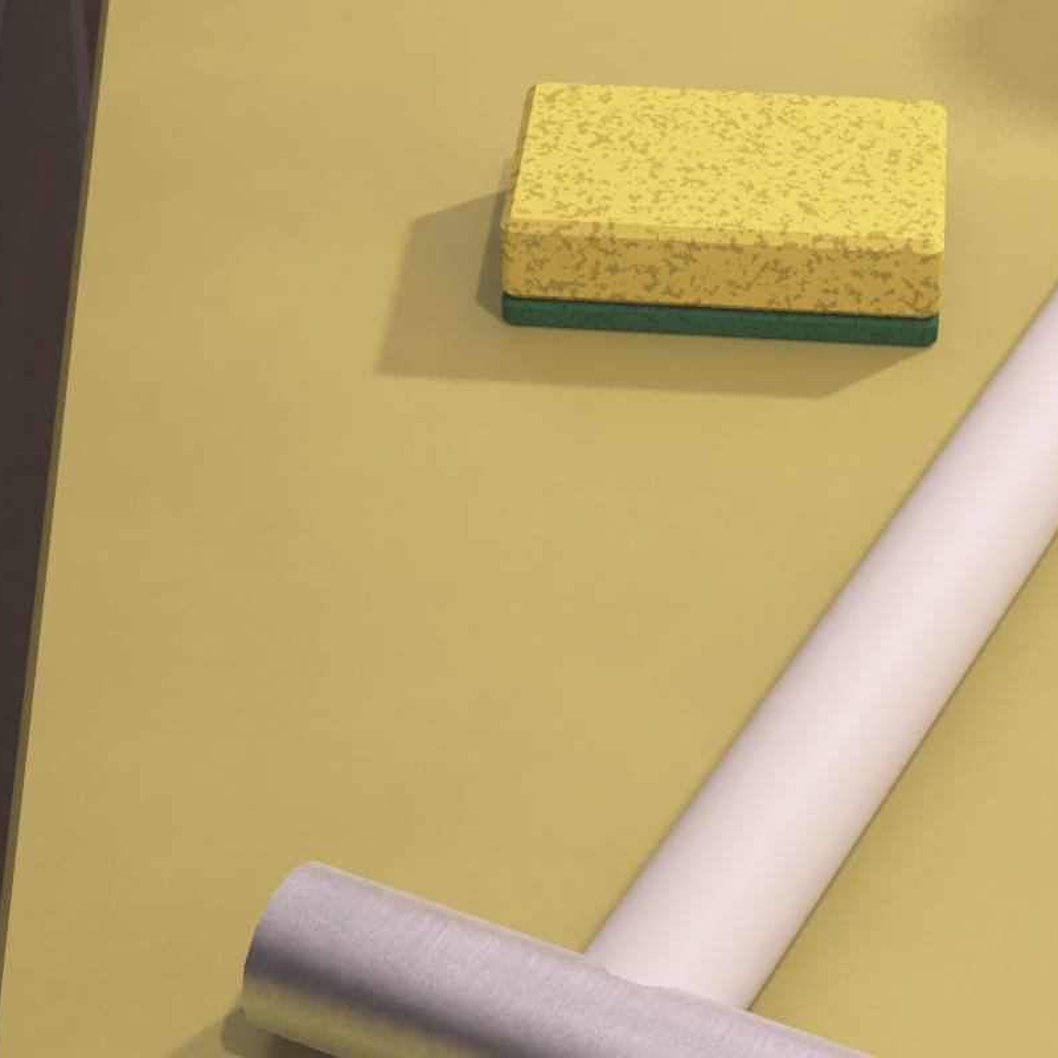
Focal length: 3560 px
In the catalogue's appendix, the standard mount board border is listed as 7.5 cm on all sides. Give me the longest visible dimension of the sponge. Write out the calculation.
Distance: about 68.7 cm
Edge pixels: (505, 203), (944, 224)
Span in the image = sqrt((944 - 505)^2 + (224 - 203)^2) = 440 px
True span = distance * span in the image / focal length = 68.7 * 440 / 3560 = 8.5 cm
